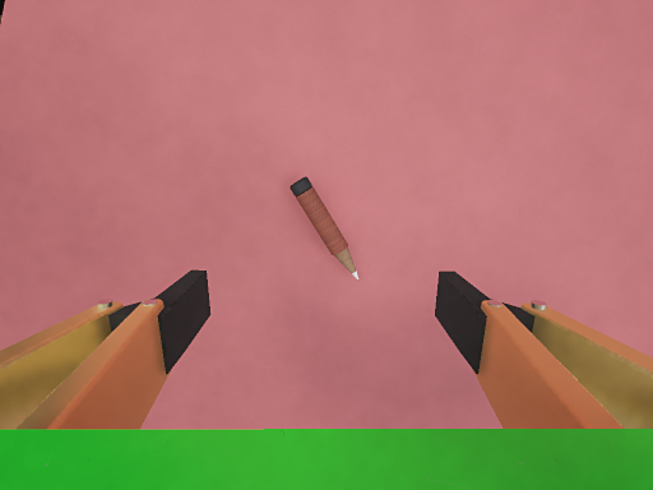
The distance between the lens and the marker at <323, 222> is 23.2 cm.
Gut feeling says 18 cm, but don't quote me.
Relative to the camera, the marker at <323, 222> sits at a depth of 23.2 cm.
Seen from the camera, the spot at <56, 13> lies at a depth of 20.6 cm.
